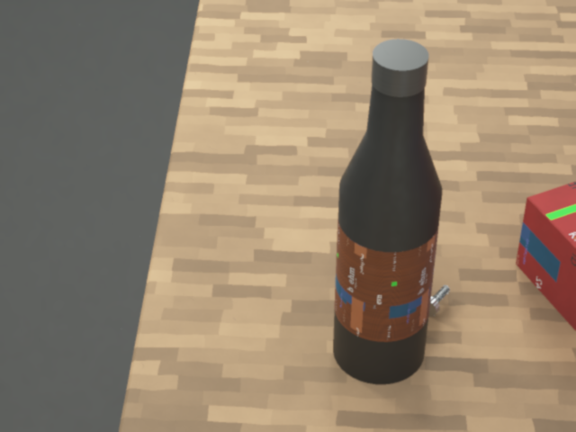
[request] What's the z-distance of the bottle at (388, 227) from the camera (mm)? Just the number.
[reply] 704
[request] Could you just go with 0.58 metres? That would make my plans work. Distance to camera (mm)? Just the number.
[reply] 704
